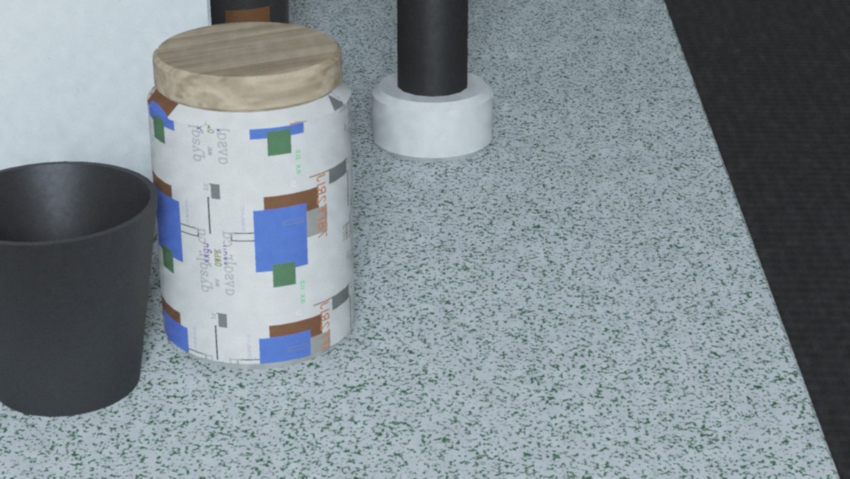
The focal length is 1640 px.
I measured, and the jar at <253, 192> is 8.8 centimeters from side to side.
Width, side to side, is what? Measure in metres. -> 0.088 m
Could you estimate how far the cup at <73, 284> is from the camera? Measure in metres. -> 0.687 m
